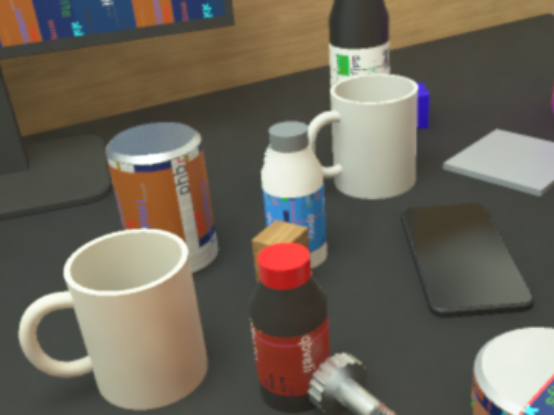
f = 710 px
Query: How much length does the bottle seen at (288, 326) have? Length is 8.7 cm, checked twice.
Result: 8.7 cm.
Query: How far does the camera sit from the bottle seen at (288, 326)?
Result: It's 32.9 cm away.
